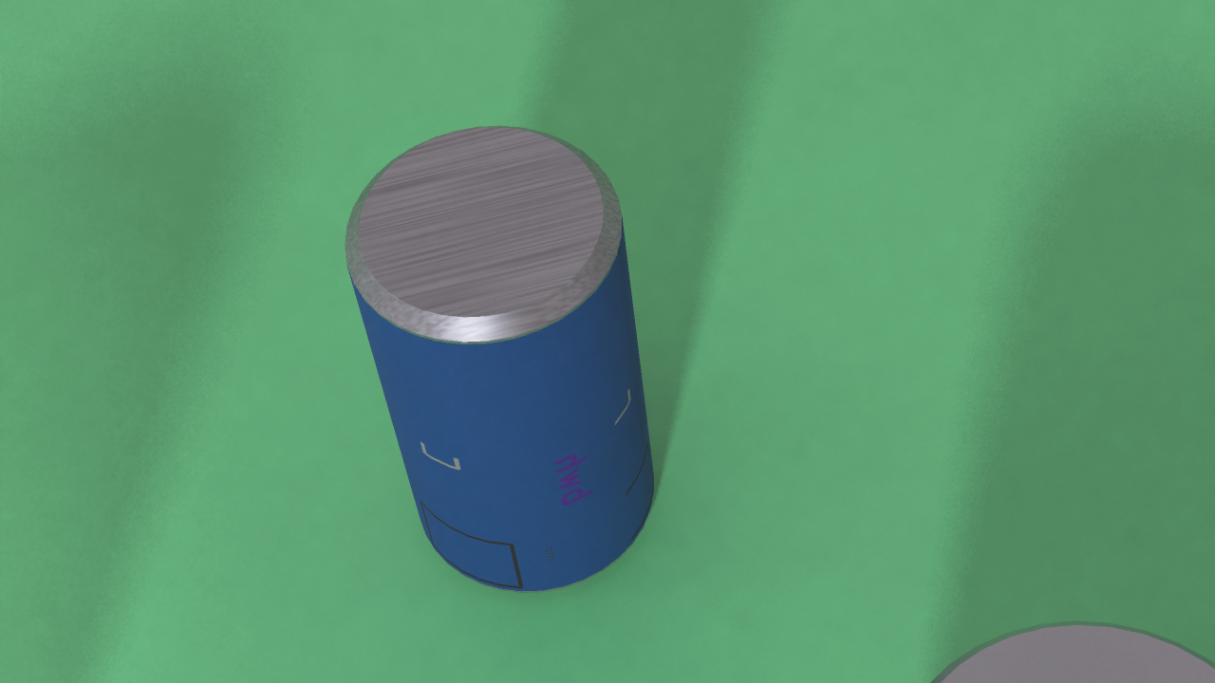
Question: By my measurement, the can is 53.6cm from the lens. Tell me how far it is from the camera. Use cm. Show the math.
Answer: Depth ≈ 53.6 cm (given)
Answer: 53.6 cm
